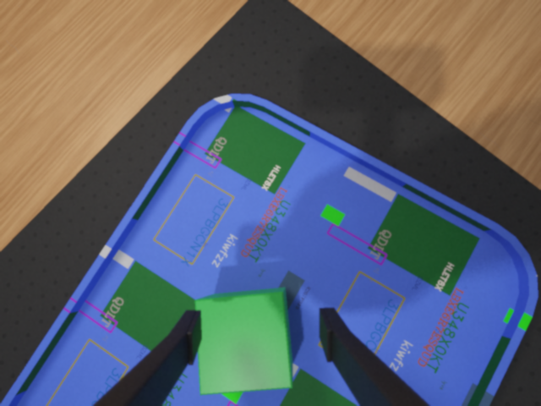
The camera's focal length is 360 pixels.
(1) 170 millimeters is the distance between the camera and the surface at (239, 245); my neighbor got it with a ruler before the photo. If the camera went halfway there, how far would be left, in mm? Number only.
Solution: 85
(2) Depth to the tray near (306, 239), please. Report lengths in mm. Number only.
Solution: 168
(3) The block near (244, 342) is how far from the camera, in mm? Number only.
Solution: 130
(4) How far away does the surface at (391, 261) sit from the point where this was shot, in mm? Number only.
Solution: 164
